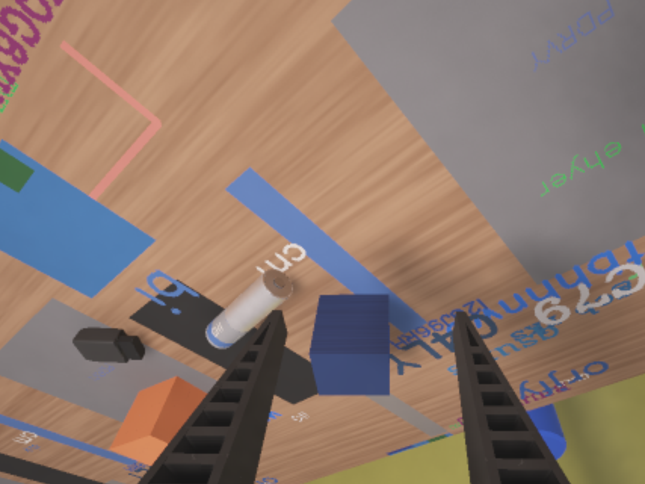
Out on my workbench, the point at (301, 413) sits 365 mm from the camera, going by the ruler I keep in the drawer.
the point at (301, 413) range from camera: 365 mm
